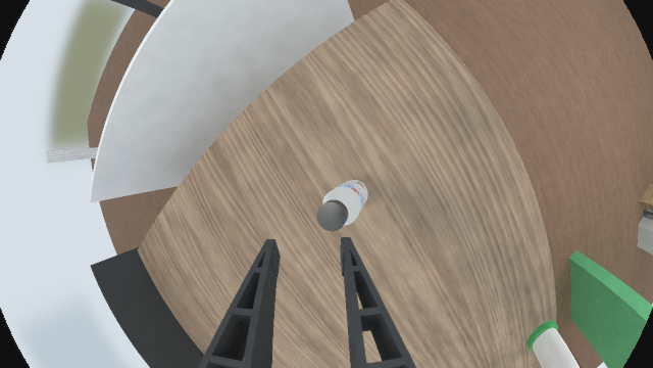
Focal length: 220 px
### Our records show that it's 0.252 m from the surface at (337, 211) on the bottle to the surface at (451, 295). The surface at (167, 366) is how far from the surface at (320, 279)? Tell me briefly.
It comes to 0.647 m.

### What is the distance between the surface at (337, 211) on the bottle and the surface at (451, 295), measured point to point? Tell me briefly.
I get 0.252 m.

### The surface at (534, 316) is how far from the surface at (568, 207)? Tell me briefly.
1.018 m

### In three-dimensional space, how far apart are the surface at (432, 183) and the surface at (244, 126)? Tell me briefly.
0.295 m

